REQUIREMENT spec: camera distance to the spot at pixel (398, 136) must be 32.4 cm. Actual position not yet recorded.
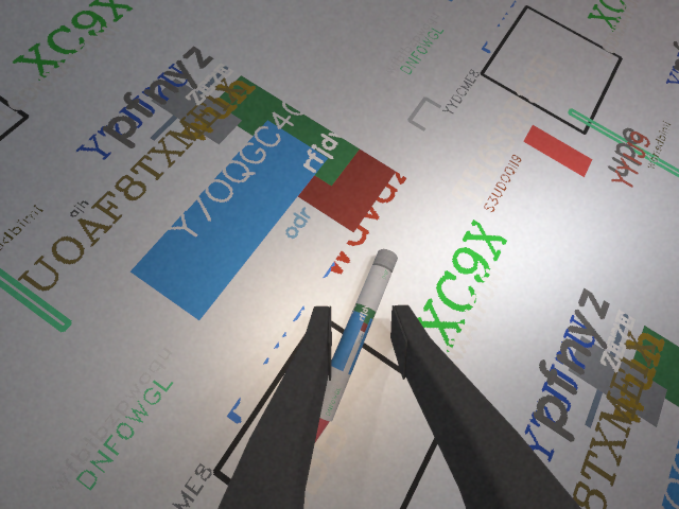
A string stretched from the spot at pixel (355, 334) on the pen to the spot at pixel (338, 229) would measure 4.9 cm.
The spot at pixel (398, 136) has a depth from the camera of 16.5 cm.
